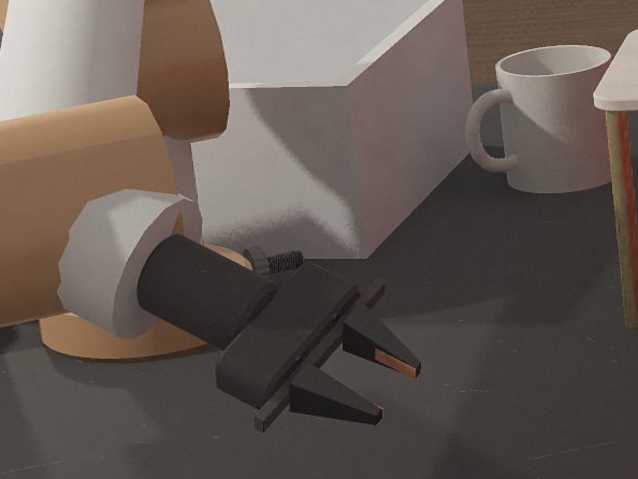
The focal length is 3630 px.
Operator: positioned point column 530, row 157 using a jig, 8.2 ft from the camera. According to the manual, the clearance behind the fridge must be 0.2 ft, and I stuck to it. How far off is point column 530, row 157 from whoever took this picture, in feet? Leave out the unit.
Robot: 8.2
